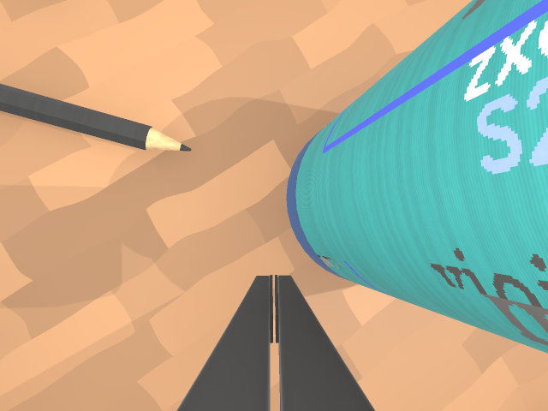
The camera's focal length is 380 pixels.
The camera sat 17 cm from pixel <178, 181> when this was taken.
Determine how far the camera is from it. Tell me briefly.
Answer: Seen from the camera, pixel <178, 181> lies at a depth of 17 cm.
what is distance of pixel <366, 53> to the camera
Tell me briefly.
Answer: Seen from the camera, pixel <366, 53> lies at a depth of 19 cm.
